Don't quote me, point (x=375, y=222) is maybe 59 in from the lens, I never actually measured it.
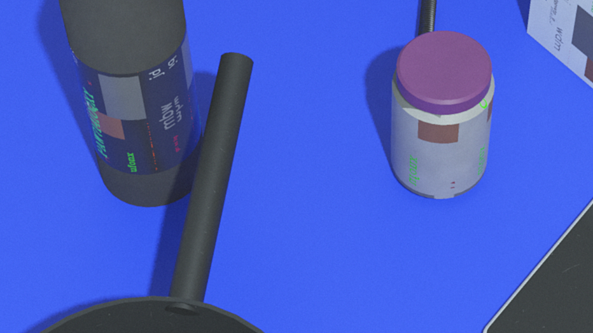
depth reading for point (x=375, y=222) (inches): 43
